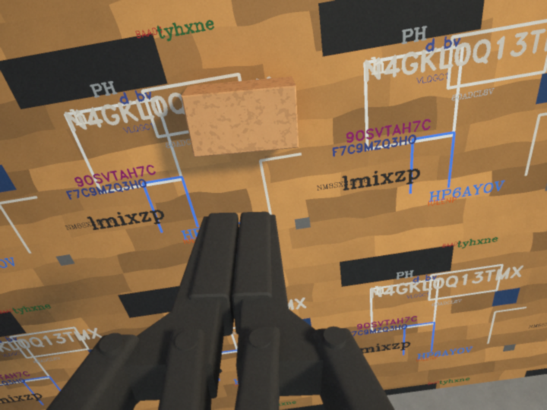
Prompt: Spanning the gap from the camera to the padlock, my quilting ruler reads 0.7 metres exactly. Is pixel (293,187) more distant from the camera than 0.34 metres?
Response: no

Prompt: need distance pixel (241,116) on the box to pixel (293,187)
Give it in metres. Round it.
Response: about 0.08 metres

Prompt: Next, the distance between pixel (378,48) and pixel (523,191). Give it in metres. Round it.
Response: about 0.17 metres

